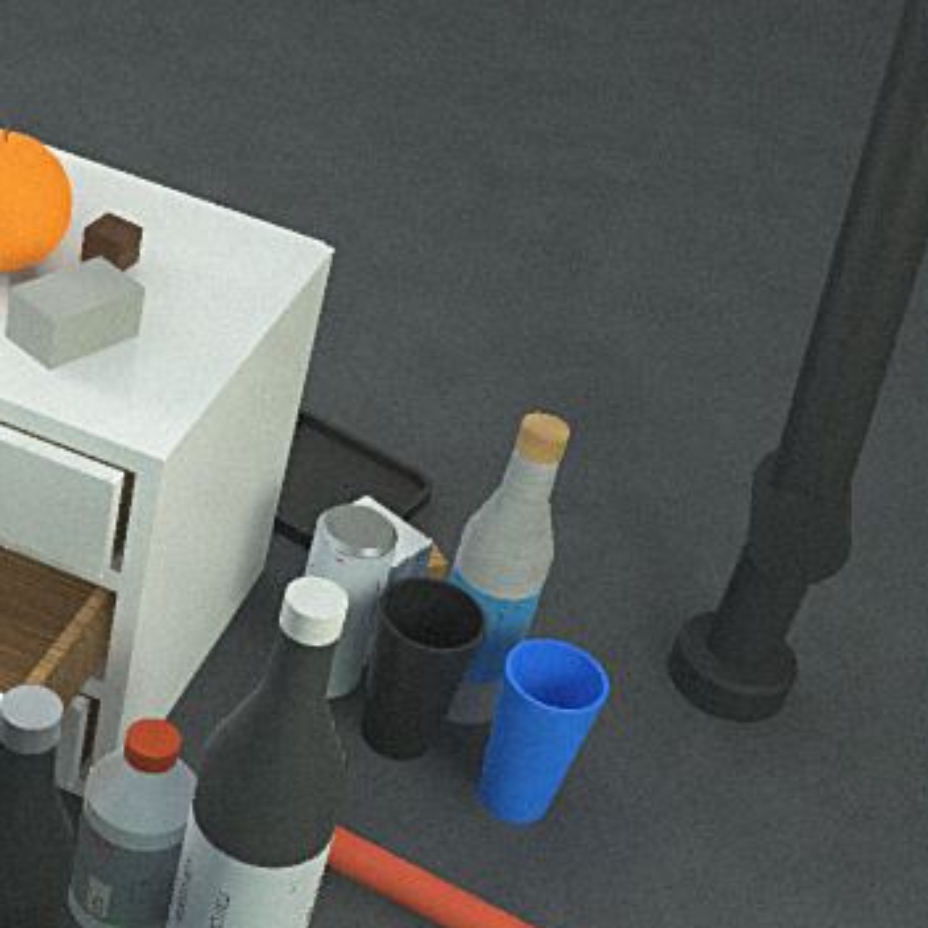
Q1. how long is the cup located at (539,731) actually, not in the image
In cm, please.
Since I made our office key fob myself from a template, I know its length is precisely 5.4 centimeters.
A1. about 11.9 centimeters

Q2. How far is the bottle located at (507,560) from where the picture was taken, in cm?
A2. about 117.8 centimeters

